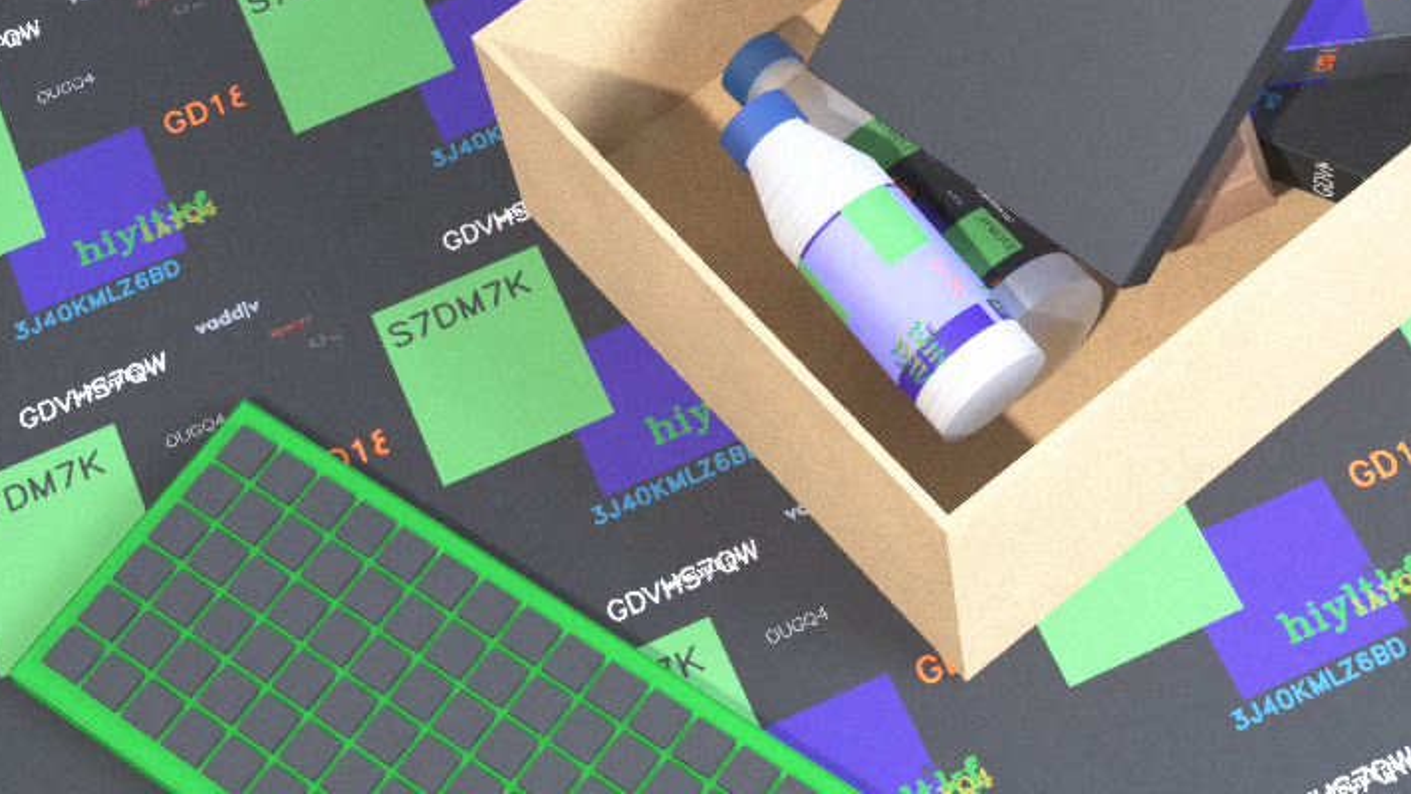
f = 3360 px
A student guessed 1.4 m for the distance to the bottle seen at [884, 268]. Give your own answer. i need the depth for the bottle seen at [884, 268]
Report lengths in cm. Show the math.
Real size ≈ 4.4 cm
Edge pixels: (826, 299), (921, 216)
Size in pixels = √((921 - 826)² + (299 - 216)²) = 126 px
Depth = focal length · real size / size in pixels = 3360 · 4.4 / 126 = 117.3 cm
